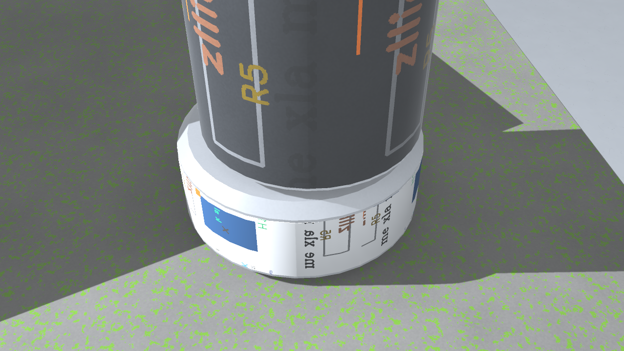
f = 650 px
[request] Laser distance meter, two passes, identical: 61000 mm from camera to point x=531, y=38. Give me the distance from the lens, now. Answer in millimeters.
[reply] About 2151 mm, going by the photo. Is 61000 mm a typo?
